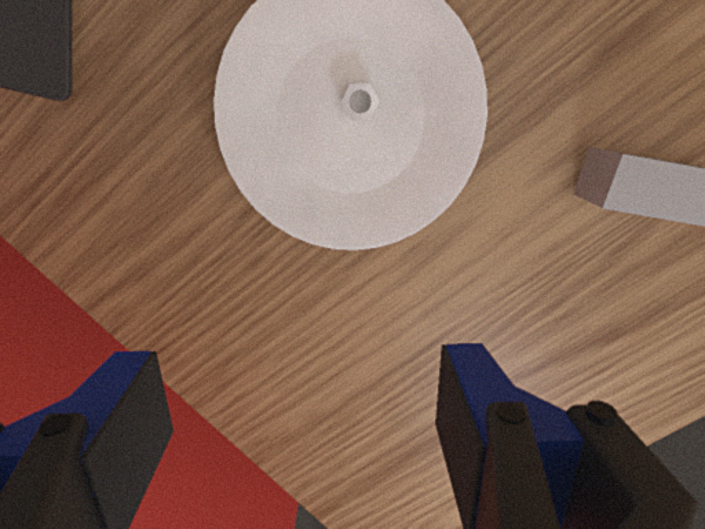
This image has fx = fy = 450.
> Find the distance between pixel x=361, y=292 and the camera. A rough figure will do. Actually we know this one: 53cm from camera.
It's 53cm.
